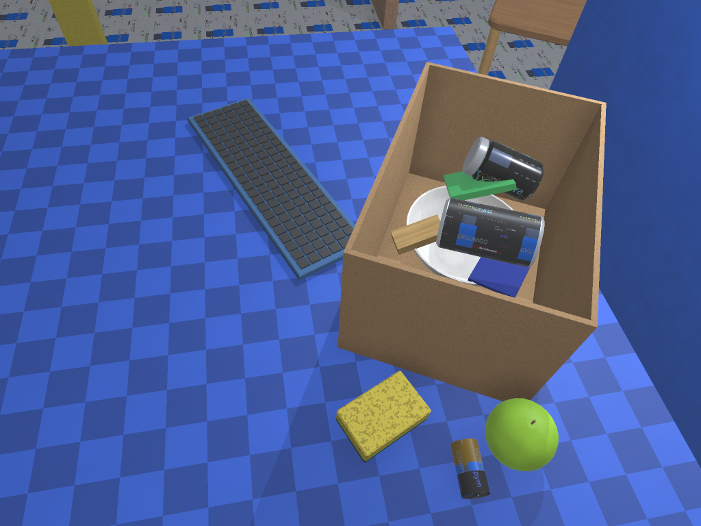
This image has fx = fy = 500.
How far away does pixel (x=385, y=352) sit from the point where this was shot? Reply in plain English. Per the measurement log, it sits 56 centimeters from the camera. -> In camera coordinates, pixel (x=385, y=352) has a depth of 56 centimeters.
